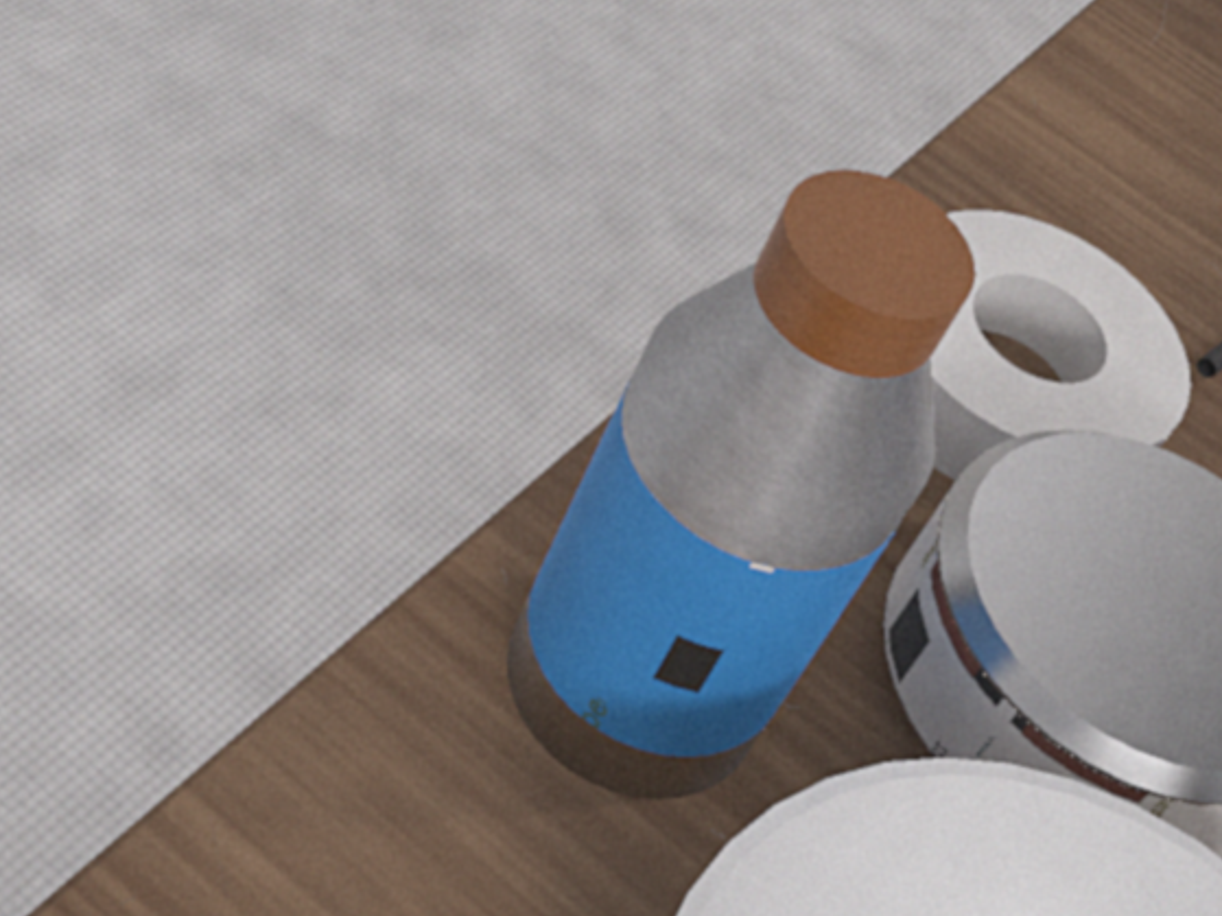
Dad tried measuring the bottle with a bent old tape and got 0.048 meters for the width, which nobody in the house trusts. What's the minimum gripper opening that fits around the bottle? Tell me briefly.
The physical width of the bottle comes out to 0.047 meters.

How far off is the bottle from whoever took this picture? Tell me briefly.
The camera is separated from the bottle by 0.317 meters.

